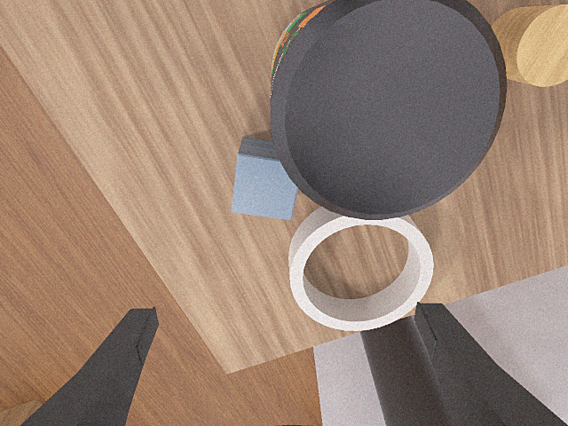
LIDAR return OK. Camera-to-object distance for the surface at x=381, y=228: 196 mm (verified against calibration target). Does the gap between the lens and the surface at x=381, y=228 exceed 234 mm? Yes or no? no
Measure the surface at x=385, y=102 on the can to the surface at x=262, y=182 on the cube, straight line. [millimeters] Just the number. 84
